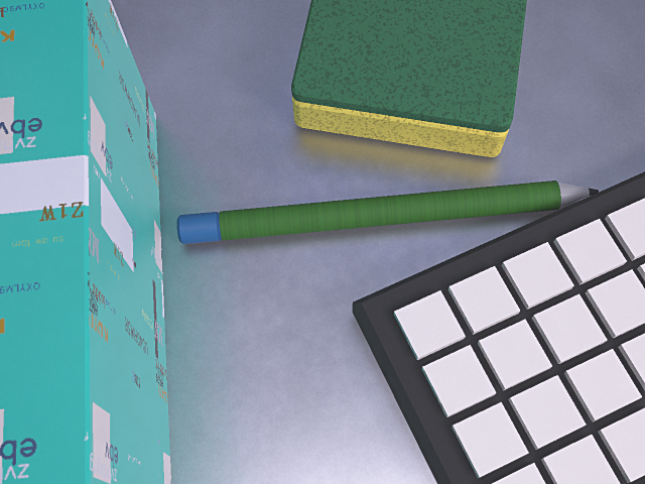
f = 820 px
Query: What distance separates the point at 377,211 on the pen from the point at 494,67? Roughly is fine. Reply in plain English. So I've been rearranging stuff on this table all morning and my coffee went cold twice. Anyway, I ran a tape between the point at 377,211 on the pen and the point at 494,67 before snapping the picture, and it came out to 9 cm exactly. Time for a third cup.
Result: You said it's 9 cm.
